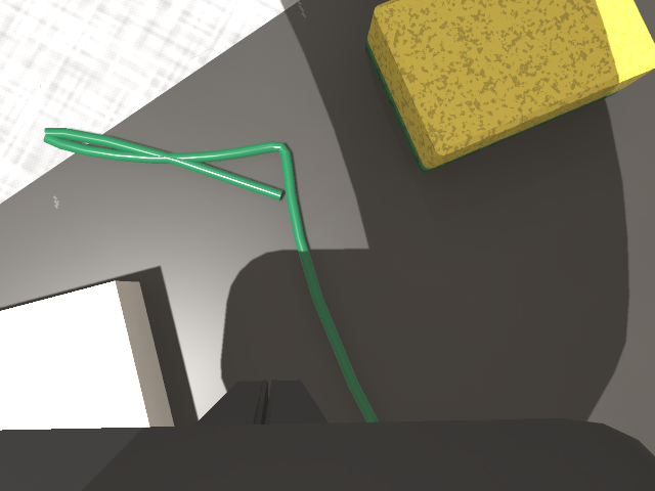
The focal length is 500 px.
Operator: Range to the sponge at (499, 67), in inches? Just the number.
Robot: 6.6
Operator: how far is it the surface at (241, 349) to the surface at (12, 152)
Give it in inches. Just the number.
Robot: 4.4
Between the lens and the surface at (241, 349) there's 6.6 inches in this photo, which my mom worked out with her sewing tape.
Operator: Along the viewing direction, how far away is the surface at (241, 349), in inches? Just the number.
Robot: 6.6
